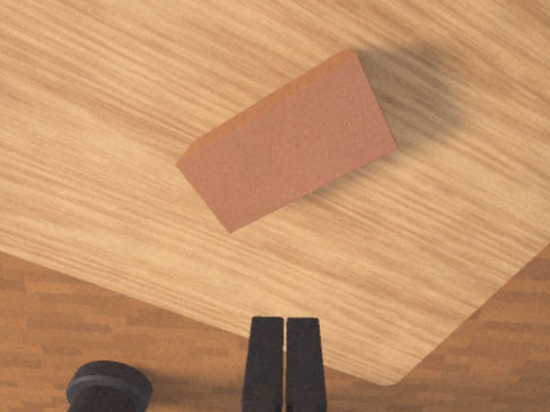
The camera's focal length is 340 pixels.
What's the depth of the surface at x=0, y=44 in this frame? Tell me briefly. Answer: 22.4cm, roughly.
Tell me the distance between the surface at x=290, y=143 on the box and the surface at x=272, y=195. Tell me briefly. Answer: About 3.6cm apart.
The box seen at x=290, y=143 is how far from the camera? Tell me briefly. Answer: Depth: 19.8cm.
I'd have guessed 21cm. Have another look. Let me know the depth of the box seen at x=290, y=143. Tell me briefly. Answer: 19.8cm from the camera.
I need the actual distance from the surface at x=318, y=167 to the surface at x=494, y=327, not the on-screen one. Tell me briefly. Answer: approx 27.2cm
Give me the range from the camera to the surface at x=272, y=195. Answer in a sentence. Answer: Its depth is about 21.5cm.
